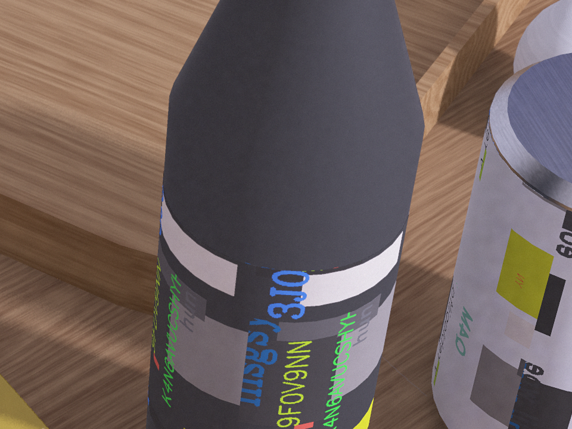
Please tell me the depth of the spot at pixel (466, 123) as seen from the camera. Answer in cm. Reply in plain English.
I'd estimate 64.5 centimetres.
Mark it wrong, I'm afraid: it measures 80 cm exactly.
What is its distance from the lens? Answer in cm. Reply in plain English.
The answer is 80 centimetres.
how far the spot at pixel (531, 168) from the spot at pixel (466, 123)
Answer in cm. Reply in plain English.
I get 23.9 centimetres.
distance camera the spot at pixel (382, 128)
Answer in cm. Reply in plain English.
That's 48.7 centimetres.
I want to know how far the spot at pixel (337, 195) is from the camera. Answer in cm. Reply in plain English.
That's 48.7 centimetres.
